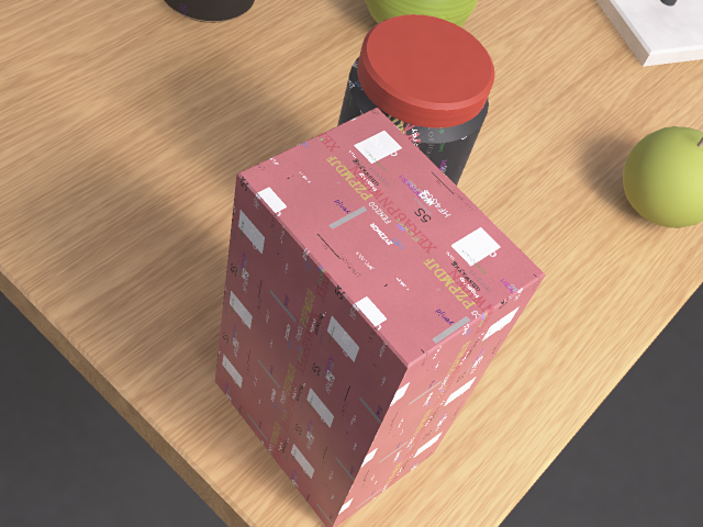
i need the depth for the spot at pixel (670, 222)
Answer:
53.1 centimeters.
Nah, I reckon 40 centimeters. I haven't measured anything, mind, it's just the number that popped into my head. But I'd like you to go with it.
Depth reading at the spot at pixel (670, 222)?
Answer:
53.1 centimeters.
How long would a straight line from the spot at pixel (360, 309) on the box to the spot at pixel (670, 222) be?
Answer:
31.2 centimeters.
